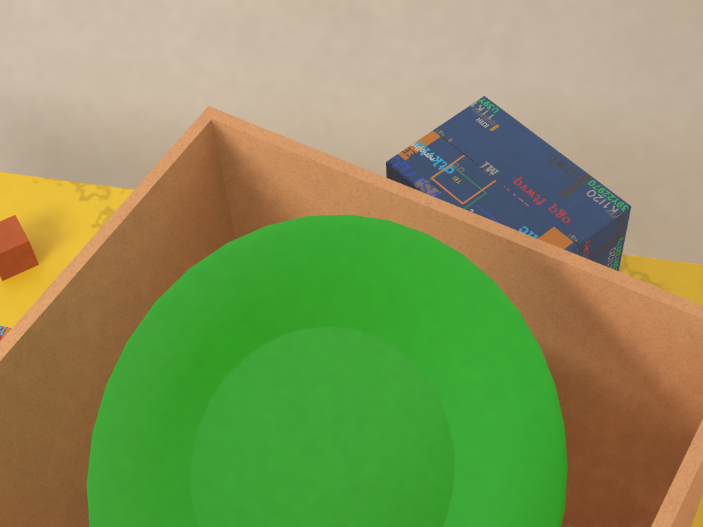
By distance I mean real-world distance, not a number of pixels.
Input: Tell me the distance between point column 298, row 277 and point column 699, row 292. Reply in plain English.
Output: Taking depth into account, point column 298, row 277 and point column 699, row 292 are 37.5 centimeters apart.
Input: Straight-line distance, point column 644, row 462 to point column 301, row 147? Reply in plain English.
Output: Between point column 644, row 462 and point column 301, row 147, the distance is 21.7 centimeters.
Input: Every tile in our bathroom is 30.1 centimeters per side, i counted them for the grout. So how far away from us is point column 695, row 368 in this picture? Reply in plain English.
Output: In camera coordinates, point column 695, row 368 has a depth of 51.5 centimeters.
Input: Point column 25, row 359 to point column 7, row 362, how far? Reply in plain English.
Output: Measured point to point, point column 25, row 359 and point column 7, row 362 are 1.1 centimeters apart.
